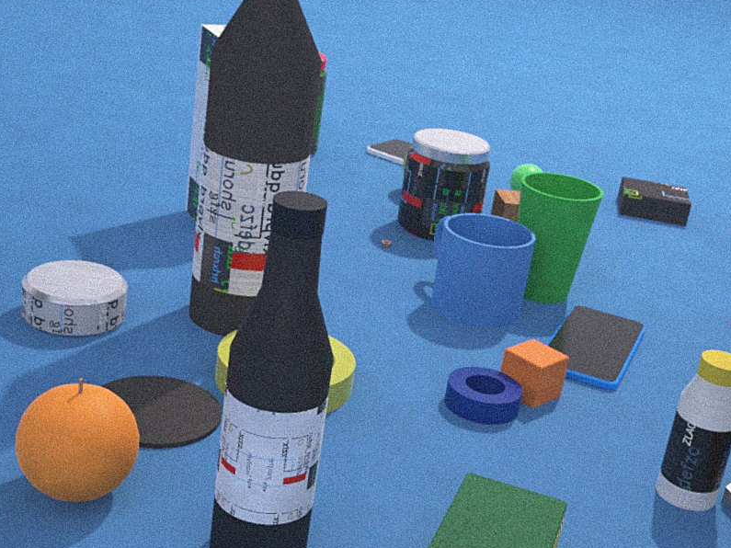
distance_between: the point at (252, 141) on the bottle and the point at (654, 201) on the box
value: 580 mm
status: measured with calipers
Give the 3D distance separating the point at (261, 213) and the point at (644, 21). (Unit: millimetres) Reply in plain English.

In the real scene, the point at (261, 213) and the point at (644, 21) are separated by 1791 mm, point to point.

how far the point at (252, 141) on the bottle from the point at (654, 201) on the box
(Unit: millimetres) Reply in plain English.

The point at (252, 141) on the bottle and the point at (654, 201) on the box are 580 mm apart.

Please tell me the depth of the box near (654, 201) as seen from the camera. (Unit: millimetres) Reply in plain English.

Relative to the camera, the box near (654, 201) sits at a depth of 1255 mm.

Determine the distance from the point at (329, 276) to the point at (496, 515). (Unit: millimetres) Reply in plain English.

Taking depth into account, the point at (329, 276) and the point at (496, 515) are 397 mm apart.

